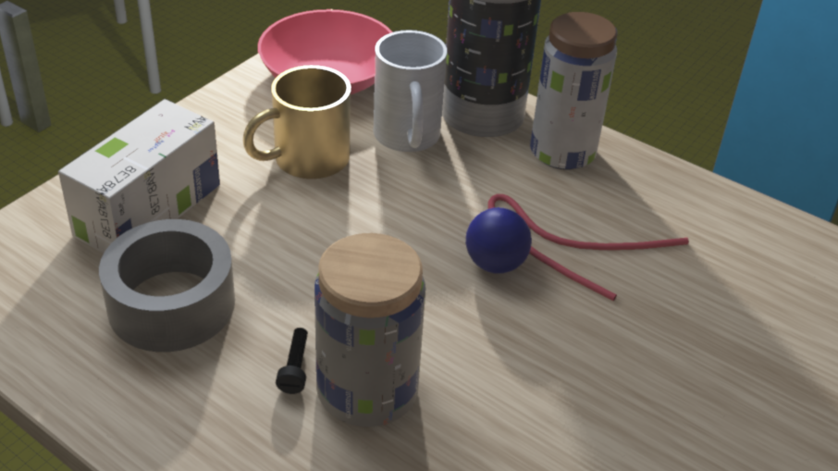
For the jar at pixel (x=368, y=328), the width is 0.075 meters.
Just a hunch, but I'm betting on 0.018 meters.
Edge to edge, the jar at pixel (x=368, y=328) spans 0.075 meters.
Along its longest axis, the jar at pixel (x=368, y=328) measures 0.145 meters.
